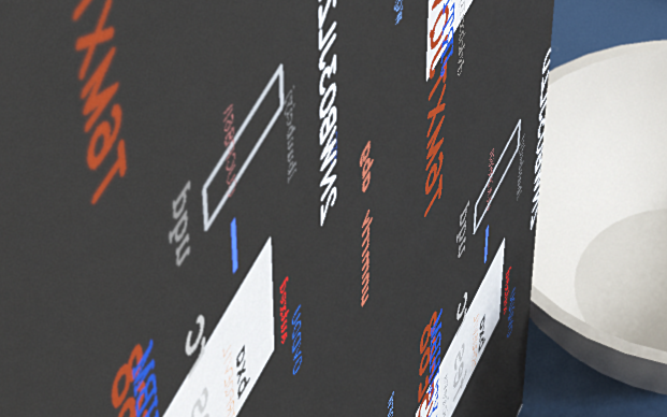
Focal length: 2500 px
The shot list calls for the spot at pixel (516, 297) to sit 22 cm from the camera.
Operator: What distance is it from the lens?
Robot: 48.2 cm.
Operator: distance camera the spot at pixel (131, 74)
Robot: 25.7 cm.
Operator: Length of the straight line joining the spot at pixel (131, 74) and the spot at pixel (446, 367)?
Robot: 19.2 cm.
